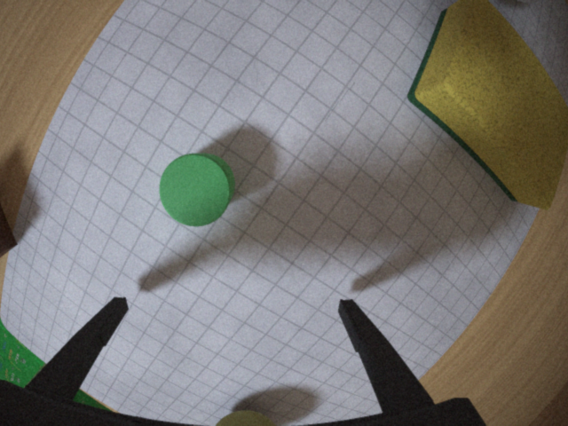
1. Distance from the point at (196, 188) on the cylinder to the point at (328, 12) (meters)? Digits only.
0.099
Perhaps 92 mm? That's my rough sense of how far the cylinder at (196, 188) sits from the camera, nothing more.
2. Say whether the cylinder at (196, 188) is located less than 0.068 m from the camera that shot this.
no
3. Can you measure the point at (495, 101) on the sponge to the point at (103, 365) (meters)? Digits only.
0.251
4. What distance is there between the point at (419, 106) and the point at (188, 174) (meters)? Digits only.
0.106
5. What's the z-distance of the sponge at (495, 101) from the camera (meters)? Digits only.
0.089
